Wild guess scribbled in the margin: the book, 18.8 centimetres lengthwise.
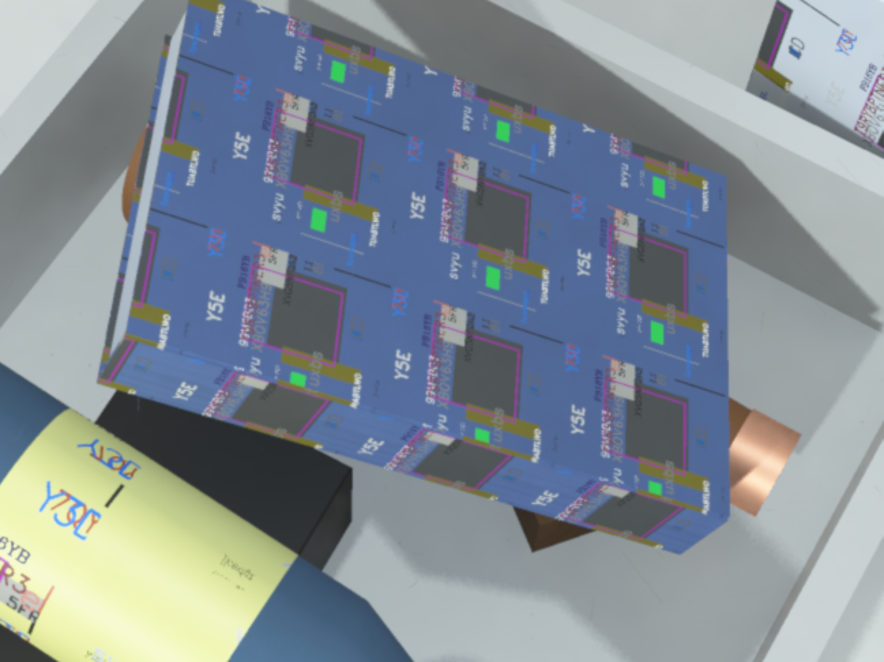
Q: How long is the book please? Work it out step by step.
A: Distance ≈ 54.8 cm
Endpoints: (136, 179), (727, 353)
Apparent size = sqrt((727 - 136)^2 + (353 - 179)^2) = 616 px
Focal length ≈ 1850 px
Actual size = distance * apparent size / focal length = 54.8 * 616 / 1850 = 18.2 cm
